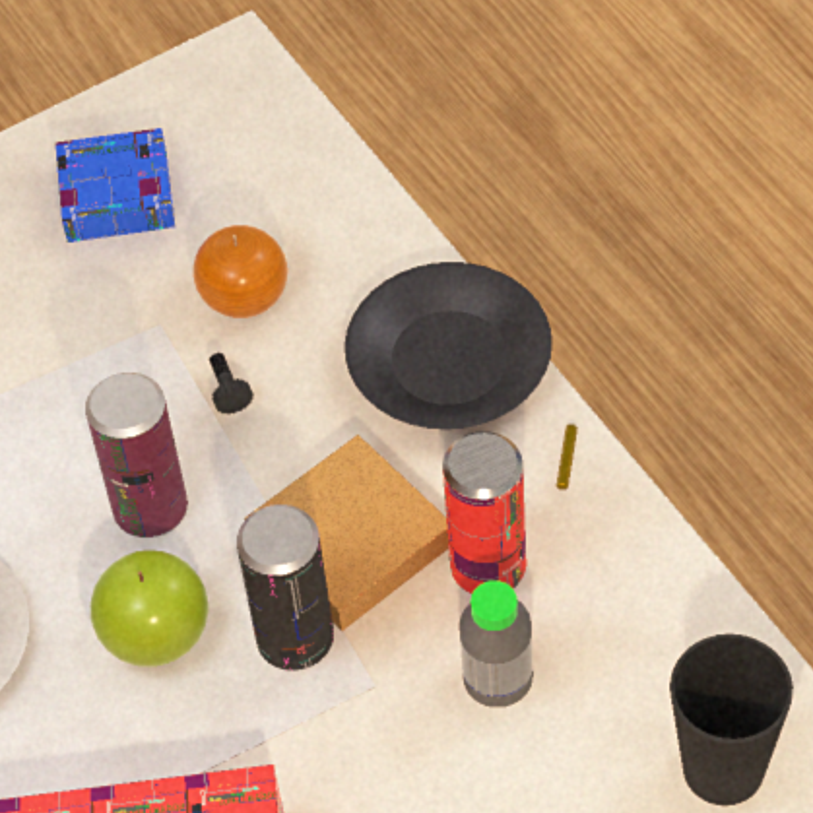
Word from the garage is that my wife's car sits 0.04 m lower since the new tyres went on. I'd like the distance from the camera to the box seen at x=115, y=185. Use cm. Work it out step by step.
True span: about 8.2 cm
Edges: (60, 192), (168, 178)
Span in pixels = sqrt((168 - 60)^2 + (192 - 178)^2) = 109 px
Focal length: about 2630 px
Depth = focal length * true span / span in pixels = 2630 * 8.2 / 109 = 197.9 cm
